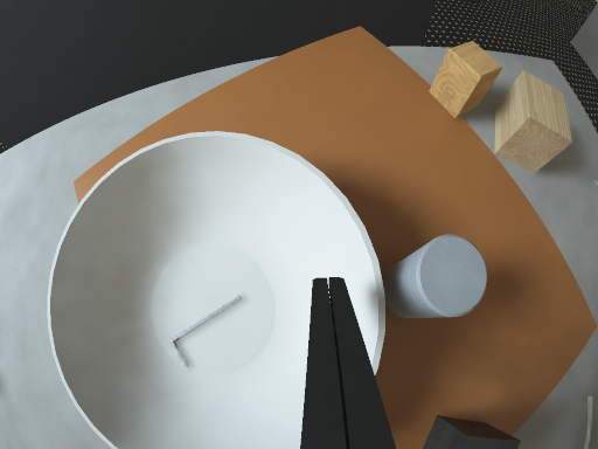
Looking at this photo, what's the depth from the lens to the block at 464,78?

It's 171mm away.

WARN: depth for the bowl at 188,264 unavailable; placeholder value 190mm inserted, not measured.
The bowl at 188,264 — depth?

It's 173mm away.

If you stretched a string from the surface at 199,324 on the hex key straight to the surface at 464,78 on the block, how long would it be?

Roughly 237mm in a straight line.

